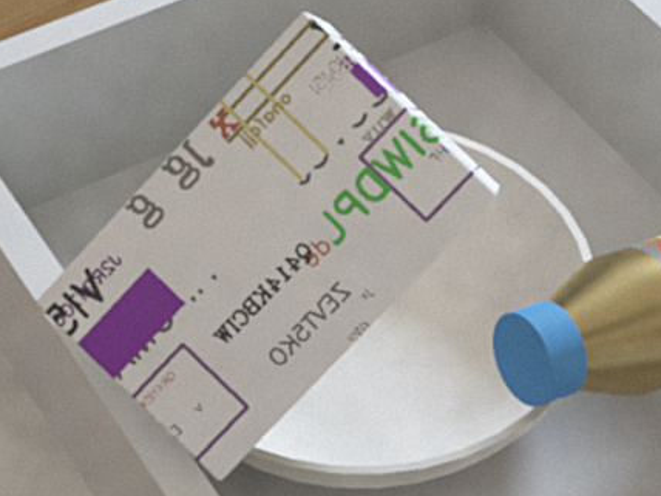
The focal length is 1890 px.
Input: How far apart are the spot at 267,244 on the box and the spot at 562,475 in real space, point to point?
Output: 157 mm.
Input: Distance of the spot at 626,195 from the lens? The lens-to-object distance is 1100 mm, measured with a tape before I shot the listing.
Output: 1100 mm.
